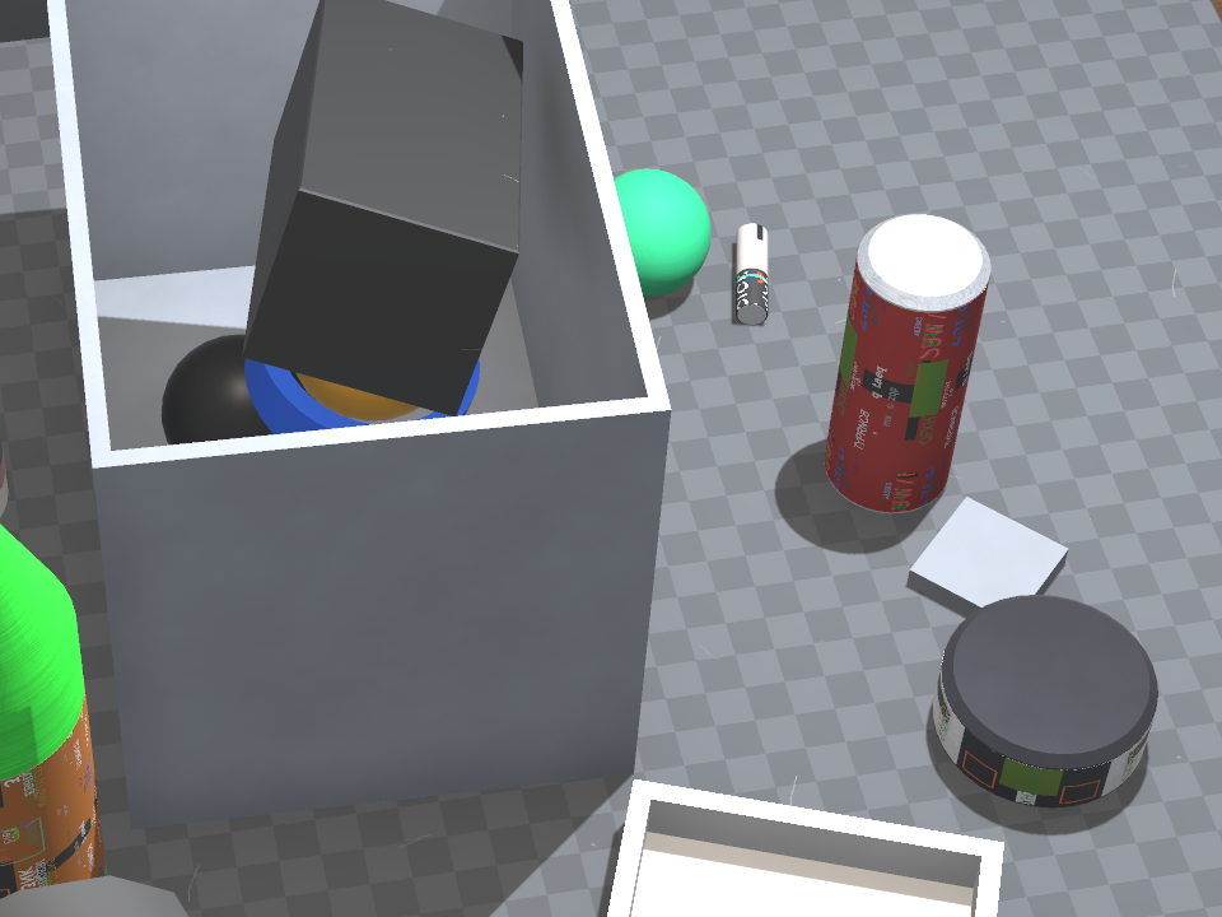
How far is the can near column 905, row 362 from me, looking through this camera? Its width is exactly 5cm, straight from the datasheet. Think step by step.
Physical span ≈ 5.0 cm (as stated)
Endpoints: (841, 353), (969, 374)
Apparent span = √((969 − 841)² + (374 − 353)²) = 130 px
Focal length ≈ 3230 px
Depth = focal length × physical span ÷ apparent span = 3230 × 5.0 ÷ 130 = 124.2 cm
